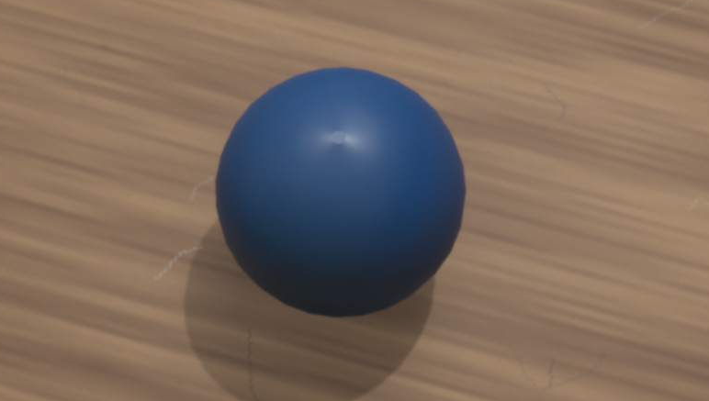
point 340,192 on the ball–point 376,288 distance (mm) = 25
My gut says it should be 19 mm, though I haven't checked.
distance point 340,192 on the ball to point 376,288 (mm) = 25
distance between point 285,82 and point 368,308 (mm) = 54
